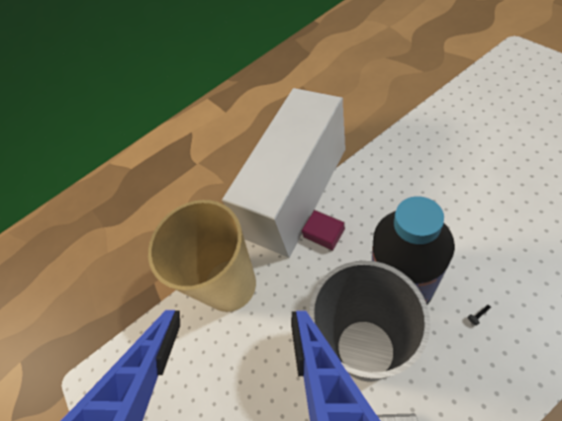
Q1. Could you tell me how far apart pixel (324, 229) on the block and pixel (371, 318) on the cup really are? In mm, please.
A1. 96 mm.

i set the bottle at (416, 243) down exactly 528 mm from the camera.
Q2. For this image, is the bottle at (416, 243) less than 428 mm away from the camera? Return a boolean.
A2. False

